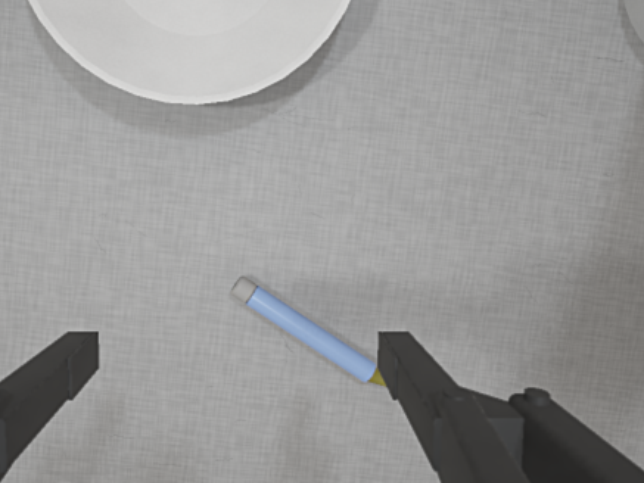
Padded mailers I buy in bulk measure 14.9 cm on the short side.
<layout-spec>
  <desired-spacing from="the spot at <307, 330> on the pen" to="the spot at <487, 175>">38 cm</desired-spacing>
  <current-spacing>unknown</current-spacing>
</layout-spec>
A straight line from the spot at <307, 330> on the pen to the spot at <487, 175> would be 11 cm long.
